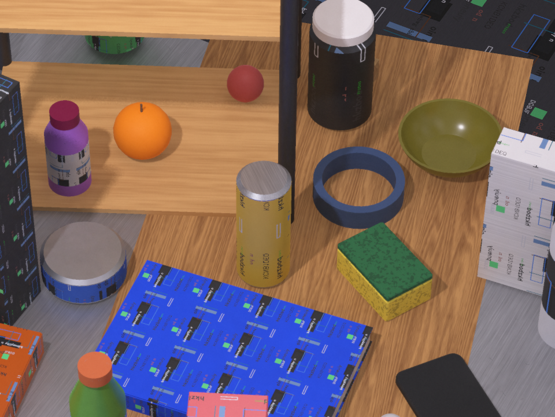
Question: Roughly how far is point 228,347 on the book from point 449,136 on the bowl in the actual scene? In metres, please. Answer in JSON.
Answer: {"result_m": 0.38}

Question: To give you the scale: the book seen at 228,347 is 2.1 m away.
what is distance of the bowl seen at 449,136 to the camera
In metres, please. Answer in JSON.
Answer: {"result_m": 2.32}

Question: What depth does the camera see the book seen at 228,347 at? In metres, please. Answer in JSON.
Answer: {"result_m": 2.1}

